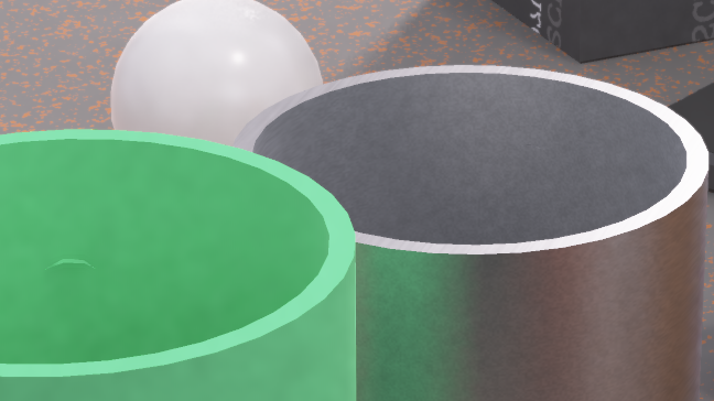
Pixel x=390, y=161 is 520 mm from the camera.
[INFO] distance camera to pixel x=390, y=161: 520 mm.
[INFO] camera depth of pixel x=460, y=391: 466 mm.
